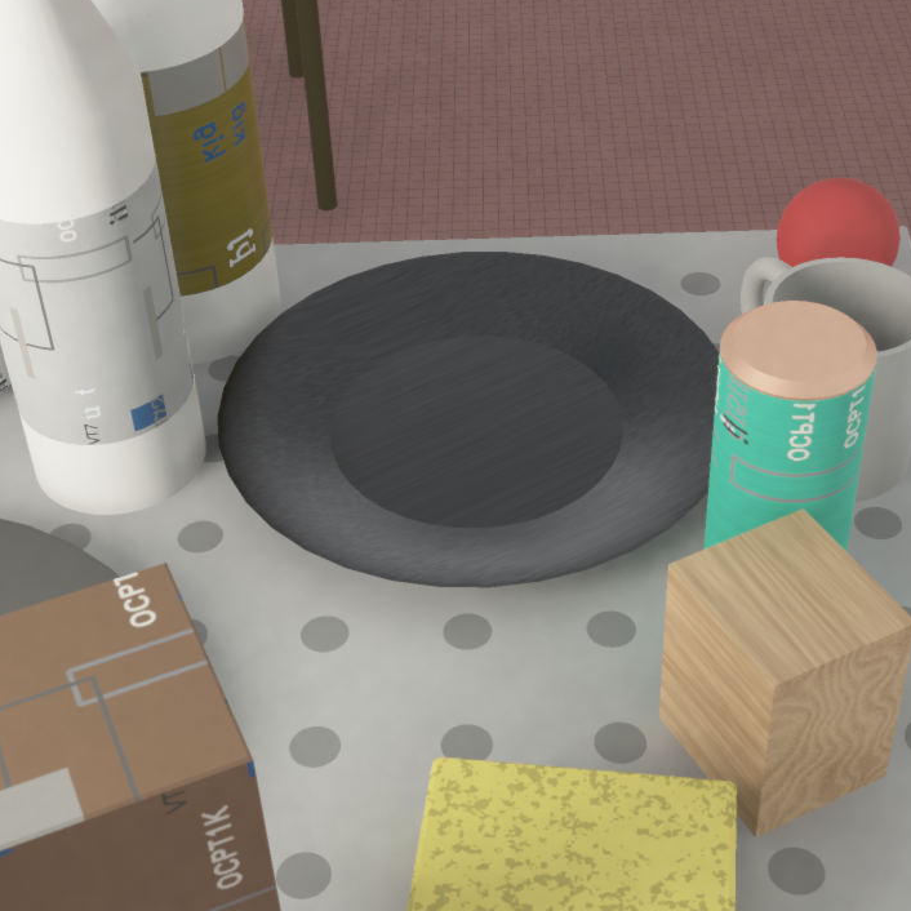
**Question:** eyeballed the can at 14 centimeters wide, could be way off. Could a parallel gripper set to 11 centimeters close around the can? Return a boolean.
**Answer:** true

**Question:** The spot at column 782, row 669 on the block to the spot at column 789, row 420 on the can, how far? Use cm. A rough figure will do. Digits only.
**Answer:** 9

